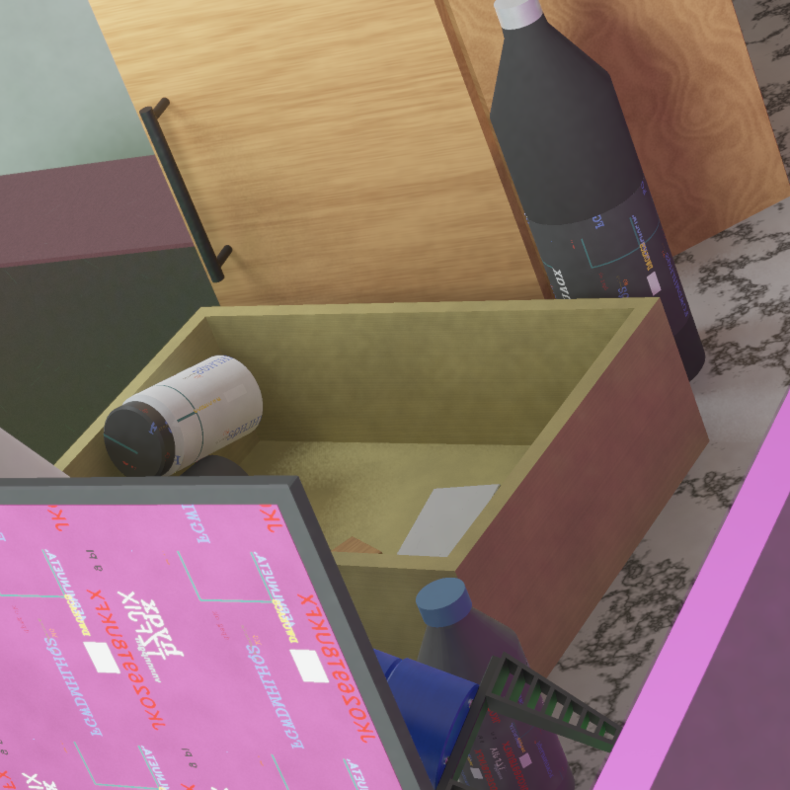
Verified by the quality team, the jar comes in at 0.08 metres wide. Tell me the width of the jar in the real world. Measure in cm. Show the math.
Physical size ≈ 8.0 cm, as given
No estimate is needed, so the answer is 8.0 cm.
